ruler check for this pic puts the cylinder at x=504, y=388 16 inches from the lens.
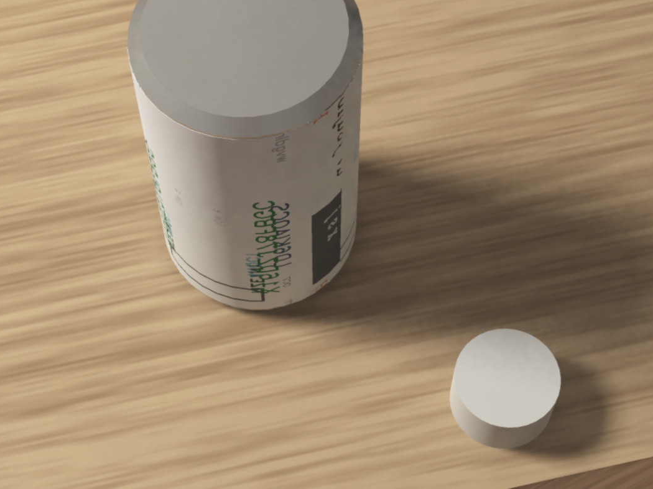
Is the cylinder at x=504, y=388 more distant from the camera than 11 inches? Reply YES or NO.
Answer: YES
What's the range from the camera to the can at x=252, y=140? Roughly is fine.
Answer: The depth is 14 inches.
